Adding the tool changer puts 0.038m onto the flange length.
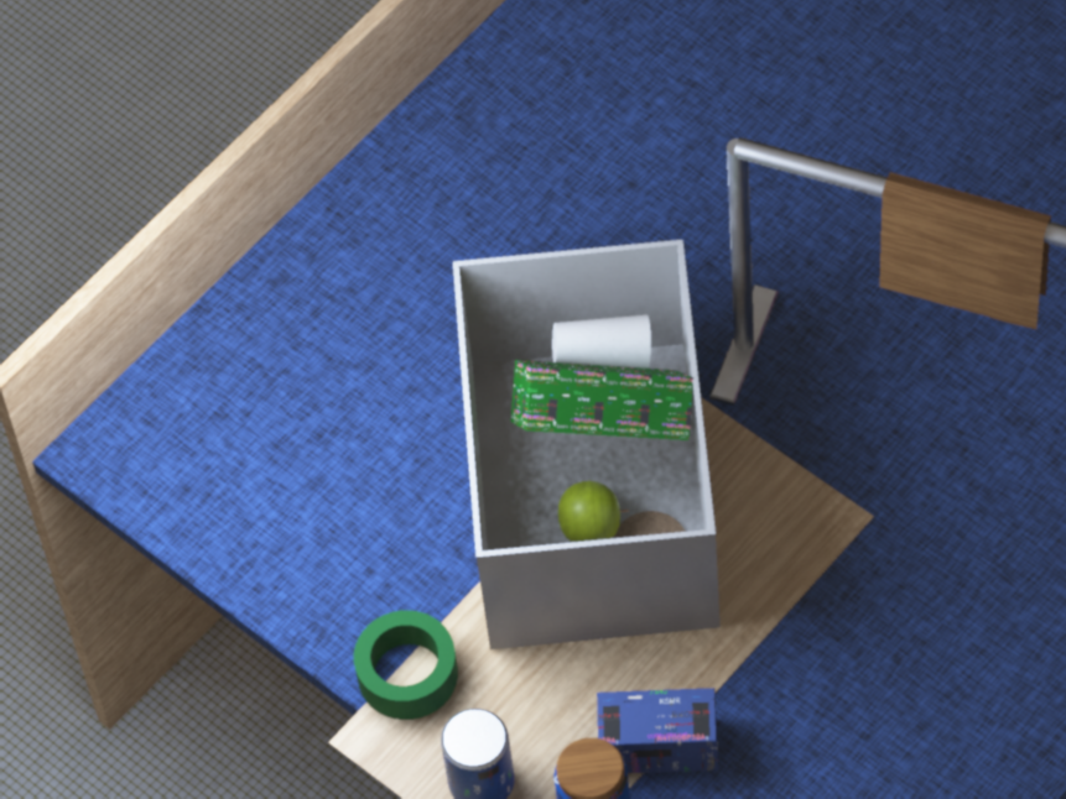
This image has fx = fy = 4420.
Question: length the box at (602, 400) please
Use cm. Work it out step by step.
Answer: Distance from the camera ≈ 489.2 cm
Edge pixels: (512, 394), (691, 406)
Size in pixels = √((691 - 512)² + (406 - 394)²) = 179 px
Real size = distance from the camera · size in pixels / focal length = 489.2 · 179 / 4420 = 19.8 cm
